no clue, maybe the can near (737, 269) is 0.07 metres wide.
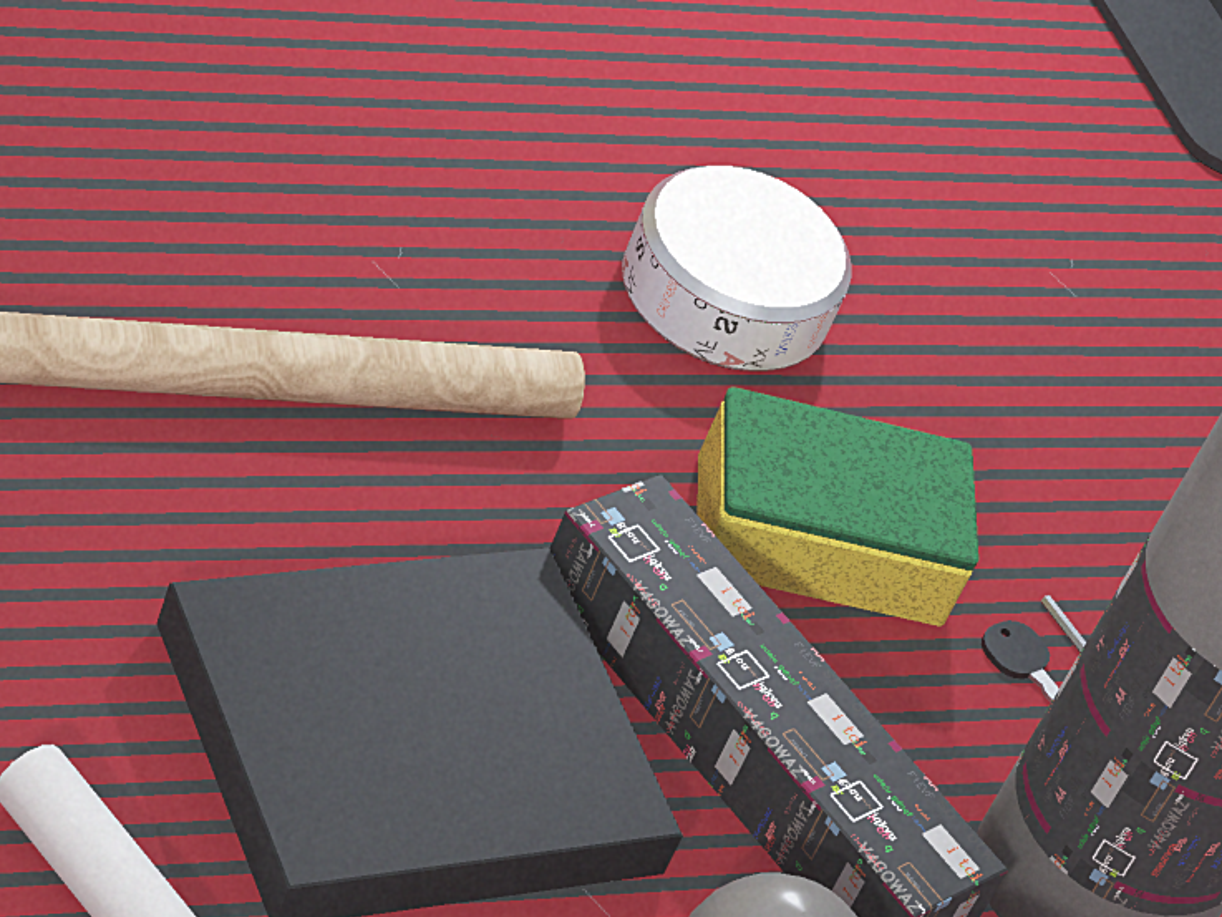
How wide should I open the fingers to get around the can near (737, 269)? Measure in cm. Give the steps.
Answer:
Distance from the camera ~ 144.6 cm
Edges: (637, 222), (834, 314)
Size in the image = sqrt((834 - 637)**2 + (314 - 222)**2) = 217 px
Focal length ~ 3790 px
Physical size = distance from the camera * size in the image / focal length = 144.6 * 217 / 3790 = 8.3 cm
